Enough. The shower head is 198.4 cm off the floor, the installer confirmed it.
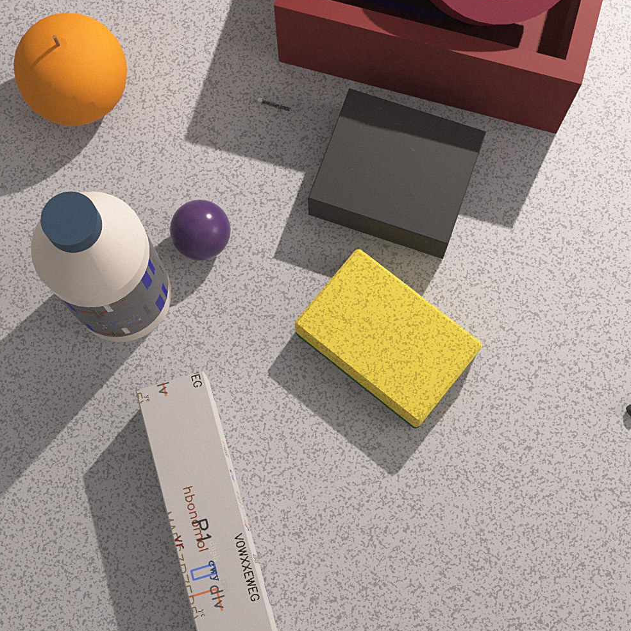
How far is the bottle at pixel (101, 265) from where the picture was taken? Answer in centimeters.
57.7

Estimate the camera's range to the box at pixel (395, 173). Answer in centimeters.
68.5

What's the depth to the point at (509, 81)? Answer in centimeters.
67.6

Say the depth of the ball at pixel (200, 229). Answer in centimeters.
67.1

